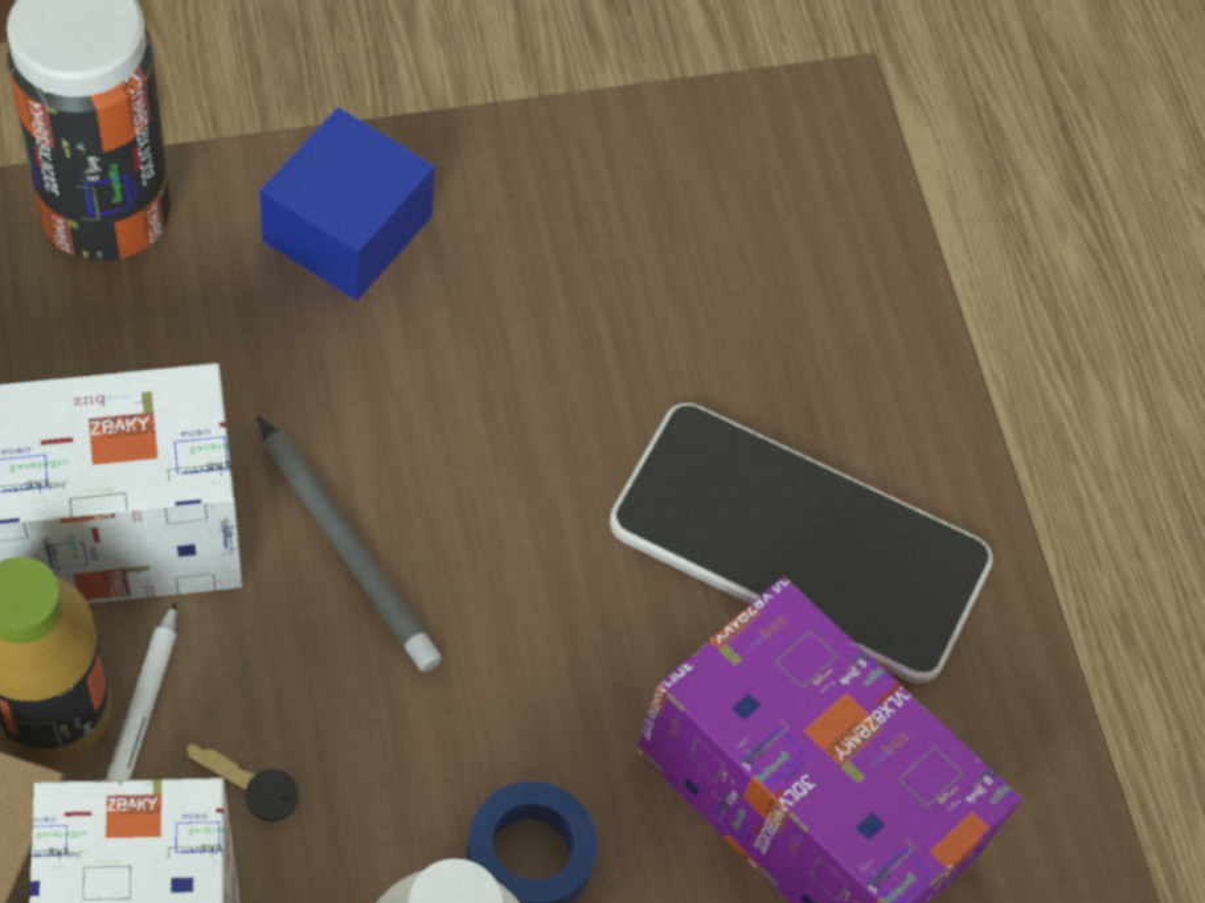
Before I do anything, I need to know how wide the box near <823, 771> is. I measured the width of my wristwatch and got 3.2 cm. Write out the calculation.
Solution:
Depth ≈ 85.5 cm
Endpoints: (700, 648), (944, 888)
Size in the image = √((944 - 700)² + (888 - 648)²) = 342 px
Focal length ≈ 2250 px
True size = depth · size in the image / focal length = 85.5 · 342 / 2250 = 13.0 cm
